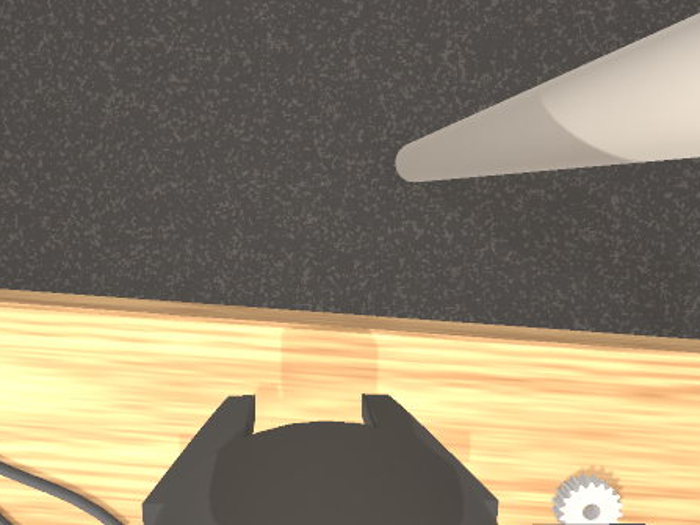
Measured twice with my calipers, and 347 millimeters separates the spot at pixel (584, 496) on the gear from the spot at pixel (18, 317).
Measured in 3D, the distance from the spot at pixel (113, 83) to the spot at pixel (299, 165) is 556 millimeters.
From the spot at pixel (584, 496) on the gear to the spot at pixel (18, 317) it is 347 millimeters.
